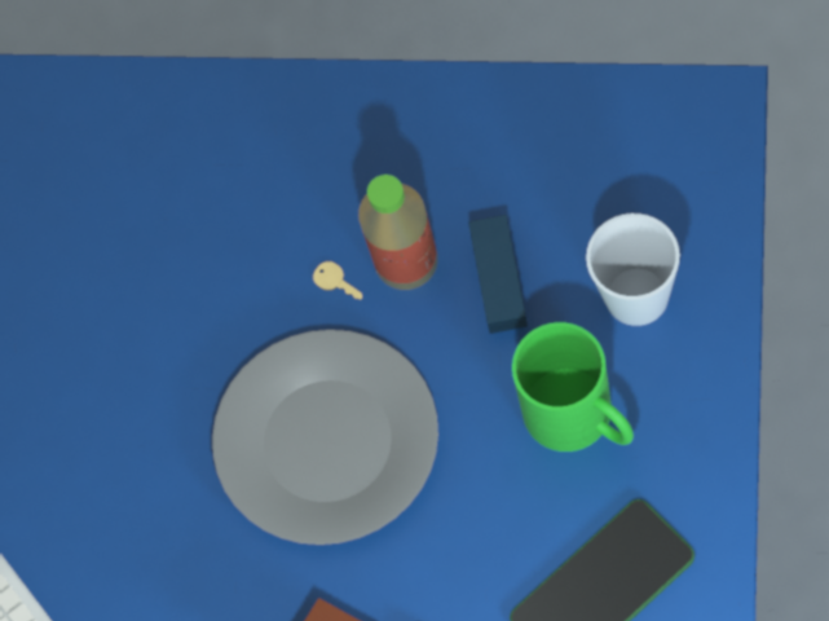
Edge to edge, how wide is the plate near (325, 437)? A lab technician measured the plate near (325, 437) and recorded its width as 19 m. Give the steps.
19 m can't be right, so I'll go by the picture.
Distance from the camera: about 238.5 cm
Edges: (246, 516), (404, 358)
Apparent span = sqrt((404 - 246)^2 + (516 - 358)^2) = 223 px
Focal length: about 2750 px
Real span = distance from the camera * apparent span / focal length = 238.5 * 223 / 2750 = 19.3 cm
